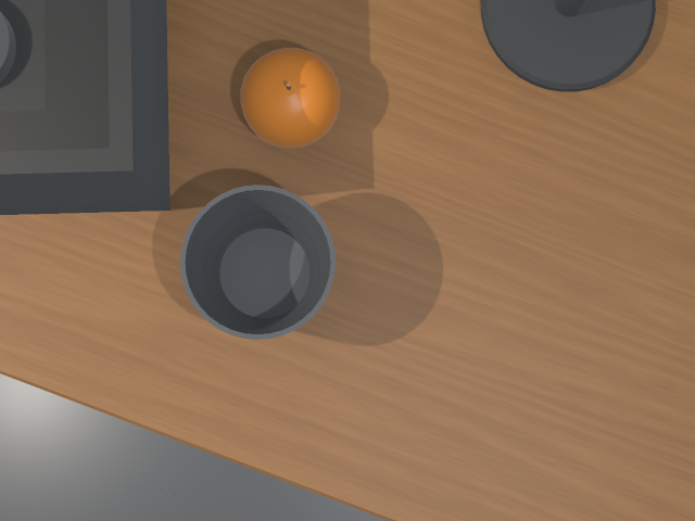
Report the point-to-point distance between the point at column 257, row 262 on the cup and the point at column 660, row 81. 28.9 cm
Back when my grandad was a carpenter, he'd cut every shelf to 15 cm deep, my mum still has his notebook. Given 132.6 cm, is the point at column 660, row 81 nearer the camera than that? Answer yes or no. yes
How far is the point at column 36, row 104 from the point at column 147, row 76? 13.3 cm
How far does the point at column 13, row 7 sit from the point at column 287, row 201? 23.9 cm
